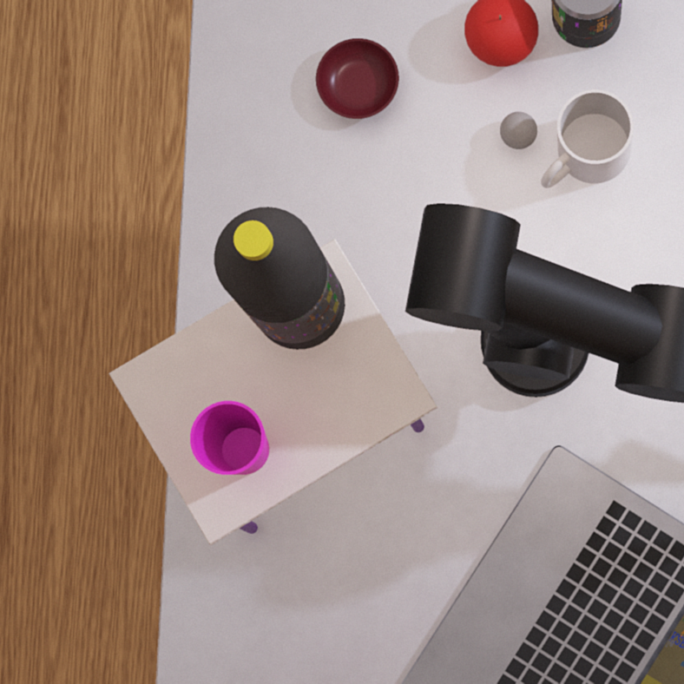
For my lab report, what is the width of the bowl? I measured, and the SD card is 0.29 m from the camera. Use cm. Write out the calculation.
Depth ~ 228.5 cm
Opposite edges: (316, 78), (398, 78)
Apparent size = 398 - 316 = 82 px
Focal length ~ 2160 px
Real size = depth * apparent size / focal length = 228.5 * 82 / 2160 = 8.7 cm
